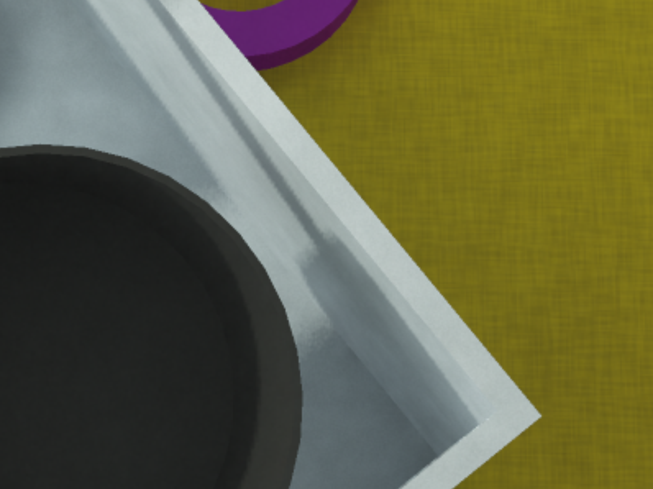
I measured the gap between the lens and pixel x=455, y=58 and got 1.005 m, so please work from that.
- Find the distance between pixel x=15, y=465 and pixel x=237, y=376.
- 0.103 m
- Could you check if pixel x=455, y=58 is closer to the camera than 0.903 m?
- No
